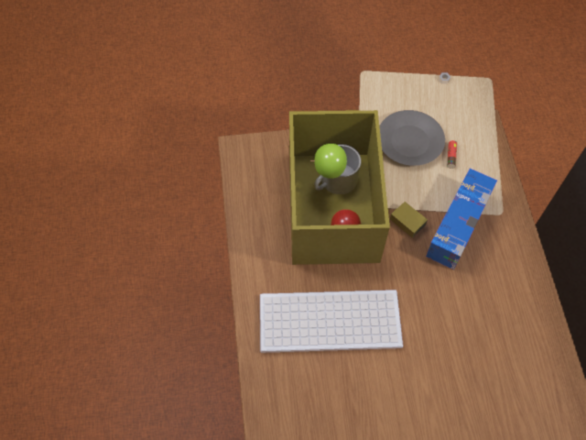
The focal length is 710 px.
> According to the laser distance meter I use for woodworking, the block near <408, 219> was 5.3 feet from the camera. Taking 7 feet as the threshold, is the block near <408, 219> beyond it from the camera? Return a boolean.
False
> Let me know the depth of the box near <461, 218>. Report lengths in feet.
5.1 feet
